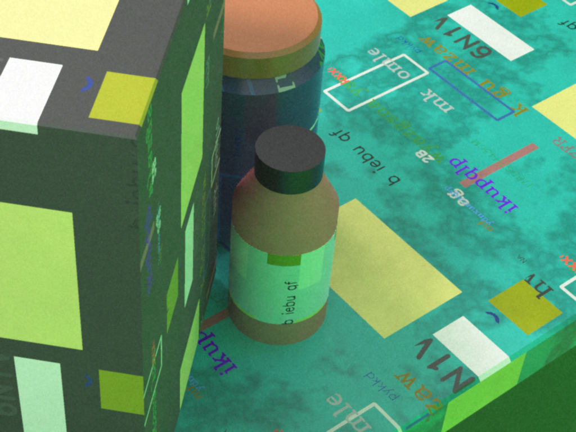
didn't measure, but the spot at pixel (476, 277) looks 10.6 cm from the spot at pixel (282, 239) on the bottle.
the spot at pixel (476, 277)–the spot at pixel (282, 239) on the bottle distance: 13.2 cm
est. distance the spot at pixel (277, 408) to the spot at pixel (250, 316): 4.5 cm
